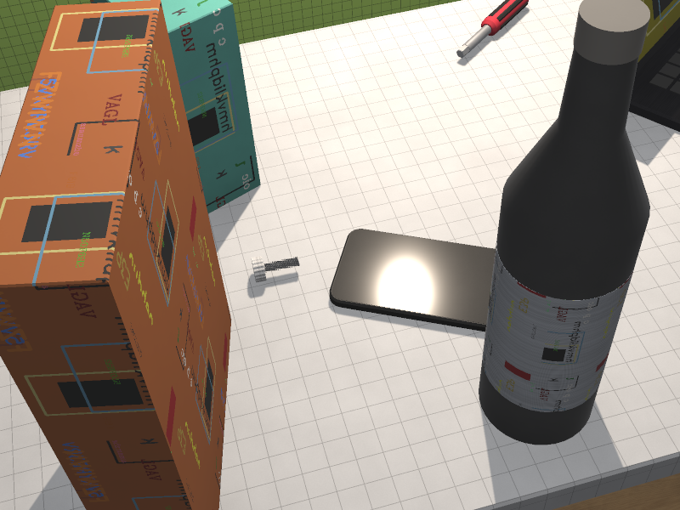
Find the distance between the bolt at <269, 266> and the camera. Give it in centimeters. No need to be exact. 69 cm
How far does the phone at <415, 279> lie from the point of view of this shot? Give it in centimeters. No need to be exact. 68 cm
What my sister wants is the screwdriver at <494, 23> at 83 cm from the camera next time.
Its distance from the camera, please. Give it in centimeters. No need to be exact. 88 cm
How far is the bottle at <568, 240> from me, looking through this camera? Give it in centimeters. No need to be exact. 45 cm
